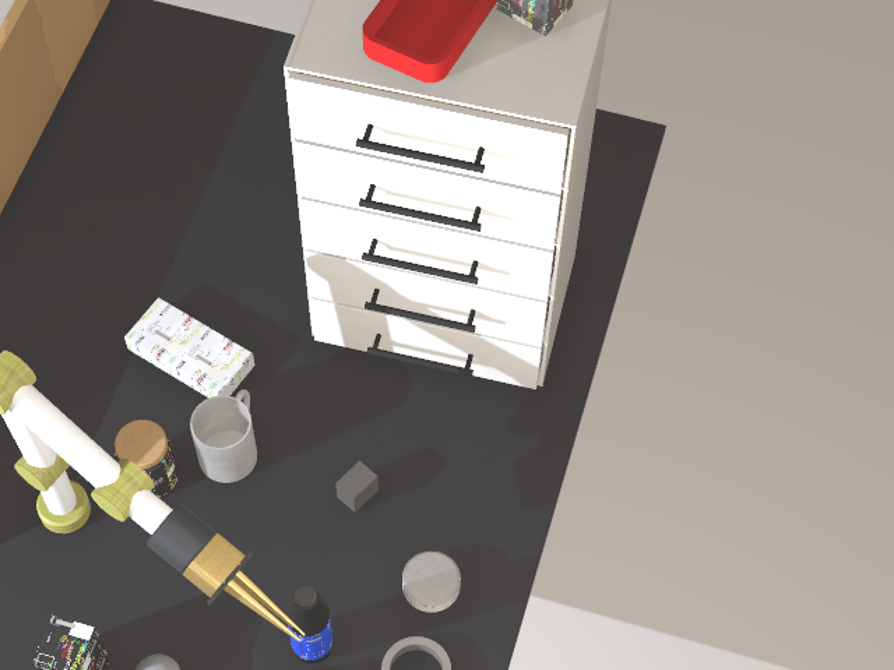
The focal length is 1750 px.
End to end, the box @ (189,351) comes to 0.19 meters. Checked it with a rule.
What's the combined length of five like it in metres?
0.95
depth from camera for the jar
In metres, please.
2.5
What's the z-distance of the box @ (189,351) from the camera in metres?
2.68
